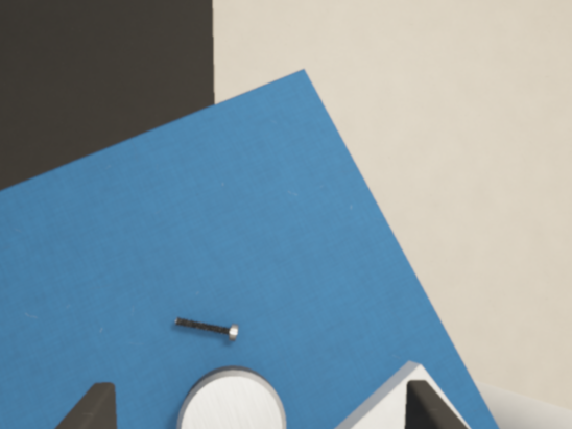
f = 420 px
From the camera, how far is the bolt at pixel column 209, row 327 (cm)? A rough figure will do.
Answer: 35 cm
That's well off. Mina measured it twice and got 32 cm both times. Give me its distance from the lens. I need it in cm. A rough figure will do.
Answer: 32 cm
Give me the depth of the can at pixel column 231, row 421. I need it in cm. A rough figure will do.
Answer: 29 cm
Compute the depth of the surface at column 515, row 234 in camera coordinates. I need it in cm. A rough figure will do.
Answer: 122 cm
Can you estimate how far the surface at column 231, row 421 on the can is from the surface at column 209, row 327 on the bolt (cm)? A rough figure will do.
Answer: 7 cm
